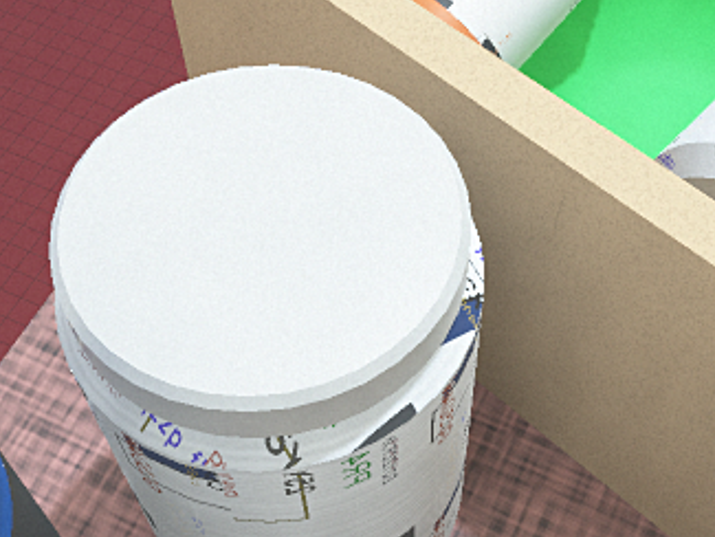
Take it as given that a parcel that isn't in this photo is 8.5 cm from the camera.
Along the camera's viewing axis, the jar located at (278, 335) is 20.7 cm out.
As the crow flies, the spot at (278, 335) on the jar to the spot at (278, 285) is 1.1 cm.
